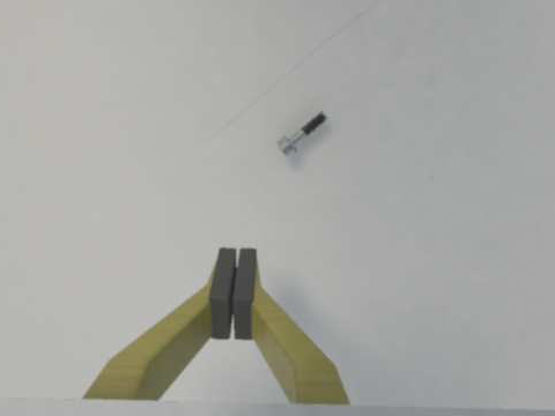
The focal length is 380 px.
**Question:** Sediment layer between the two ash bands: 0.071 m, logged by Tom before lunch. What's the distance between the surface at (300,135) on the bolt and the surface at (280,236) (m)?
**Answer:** 0.047 m

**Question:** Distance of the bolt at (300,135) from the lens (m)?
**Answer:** It's roughly 0.135 m from the lens.

